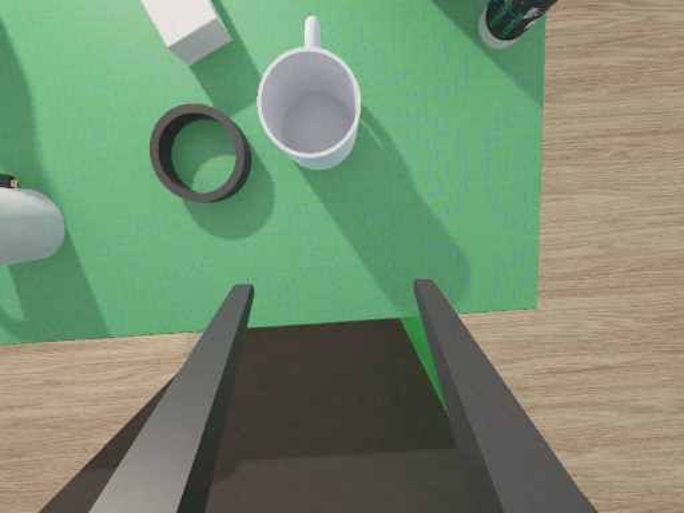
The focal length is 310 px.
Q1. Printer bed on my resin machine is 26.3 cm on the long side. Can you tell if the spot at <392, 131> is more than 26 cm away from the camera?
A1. yes

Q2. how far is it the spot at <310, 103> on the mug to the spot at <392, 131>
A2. around 8.8 cm

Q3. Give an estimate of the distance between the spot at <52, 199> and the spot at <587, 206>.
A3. around 145.6 cm

